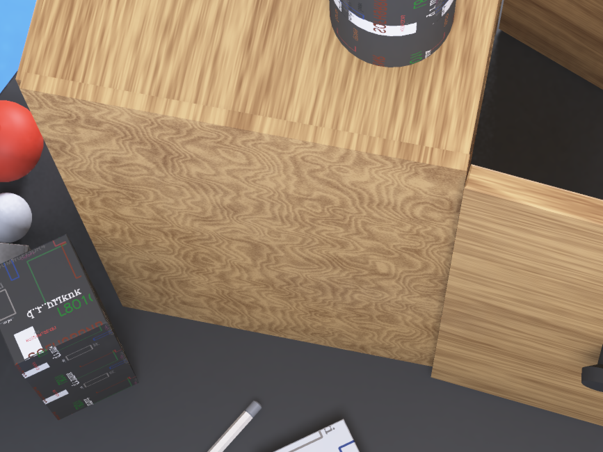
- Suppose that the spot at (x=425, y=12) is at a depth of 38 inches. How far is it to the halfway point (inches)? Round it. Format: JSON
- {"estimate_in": 19}
